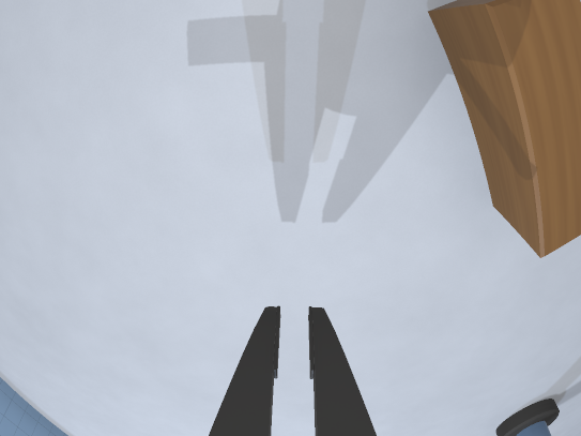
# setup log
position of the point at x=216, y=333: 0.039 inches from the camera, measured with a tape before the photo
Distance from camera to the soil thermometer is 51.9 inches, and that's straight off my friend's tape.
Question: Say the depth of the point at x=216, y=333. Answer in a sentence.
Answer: I think there's been a mix-up: it looks like 8.2 inches, not 0.039 inches.

